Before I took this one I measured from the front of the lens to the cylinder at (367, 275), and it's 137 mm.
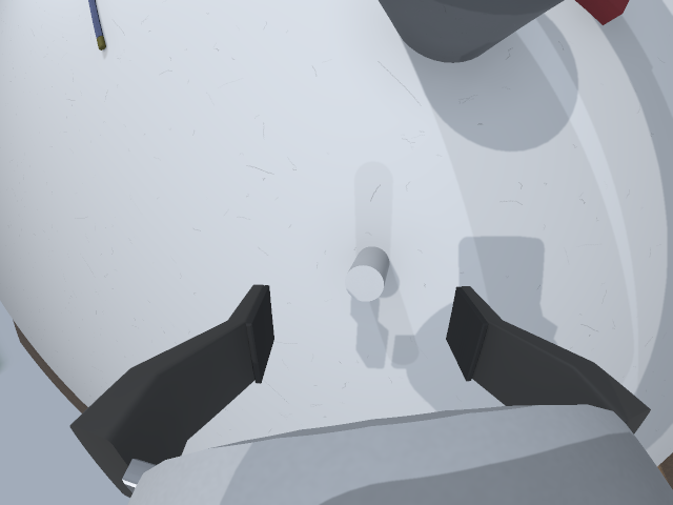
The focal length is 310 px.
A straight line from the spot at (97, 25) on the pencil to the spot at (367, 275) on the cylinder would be 280 mm long.
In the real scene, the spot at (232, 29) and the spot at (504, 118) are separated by 152 mm, point to point.
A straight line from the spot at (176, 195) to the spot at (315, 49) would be 123 mm long.
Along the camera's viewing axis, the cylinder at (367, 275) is 137 mm out.
